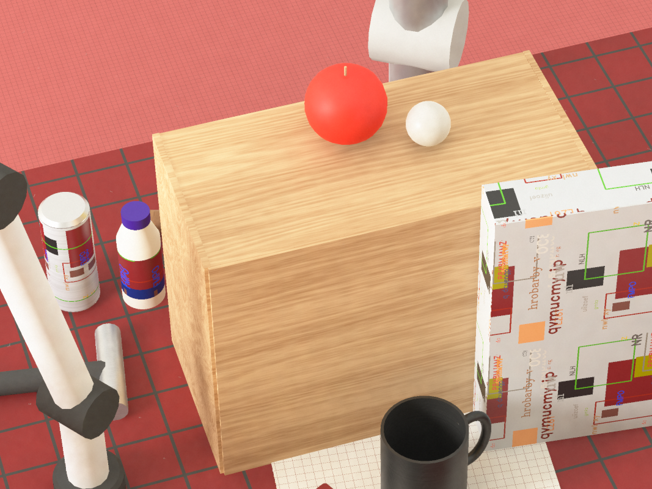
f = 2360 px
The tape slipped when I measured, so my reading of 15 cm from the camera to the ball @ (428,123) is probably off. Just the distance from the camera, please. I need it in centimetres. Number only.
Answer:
221
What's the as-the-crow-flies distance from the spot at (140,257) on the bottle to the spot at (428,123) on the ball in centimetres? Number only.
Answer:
39
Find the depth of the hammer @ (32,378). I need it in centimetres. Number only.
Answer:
241
